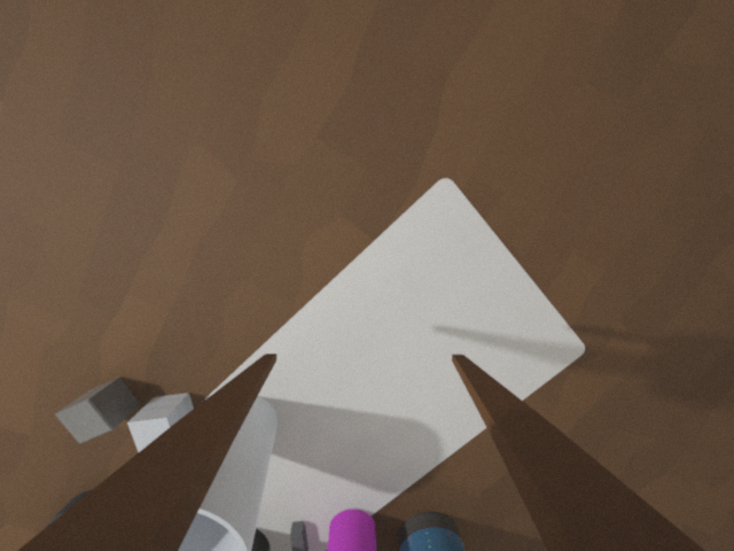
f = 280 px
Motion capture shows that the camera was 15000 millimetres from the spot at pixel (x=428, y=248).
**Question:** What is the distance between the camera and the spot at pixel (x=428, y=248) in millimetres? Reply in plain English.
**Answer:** 15000 millimetres can't be right. It looks like about 222 millimetres.

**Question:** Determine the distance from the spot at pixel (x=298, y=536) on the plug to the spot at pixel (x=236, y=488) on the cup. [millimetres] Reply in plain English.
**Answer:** The distance is about 165 millimetres.

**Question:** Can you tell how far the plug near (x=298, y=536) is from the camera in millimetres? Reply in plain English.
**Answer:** It's 272 millimetres away.

